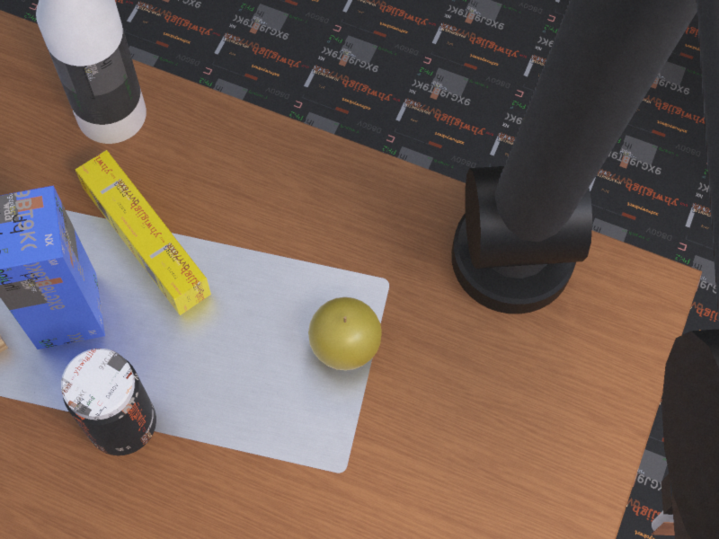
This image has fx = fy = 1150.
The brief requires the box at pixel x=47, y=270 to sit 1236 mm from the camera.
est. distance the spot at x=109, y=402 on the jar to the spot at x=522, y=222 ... 397 mm
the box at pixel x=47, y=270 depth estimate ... 997 mm
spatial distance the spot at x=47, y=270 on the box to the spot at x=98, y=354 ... 86 mm
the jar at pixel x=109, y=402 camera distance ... 993 mm
